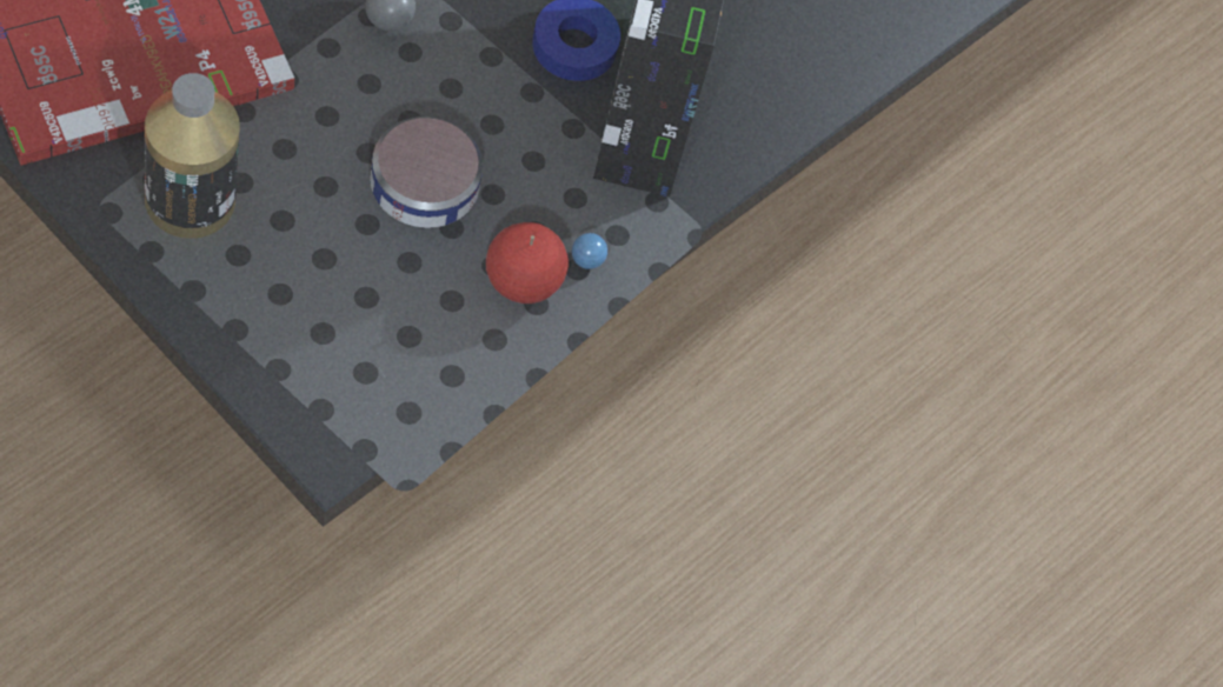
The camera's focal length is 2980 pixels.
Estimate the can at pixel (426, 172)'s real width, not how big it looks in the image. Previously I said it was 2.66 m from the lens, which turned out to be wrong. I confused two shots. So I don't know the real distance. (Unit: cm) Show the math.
Depth ≈ 229.3 cm
Edges: (373, 163), (481, 181)
Size in pixels = √((481 - 373)² + (181 - 163)²) = 109 px
True size = depth × size in pixels / focal length = 229.3 × 109 / 2980 = 8.4 cm
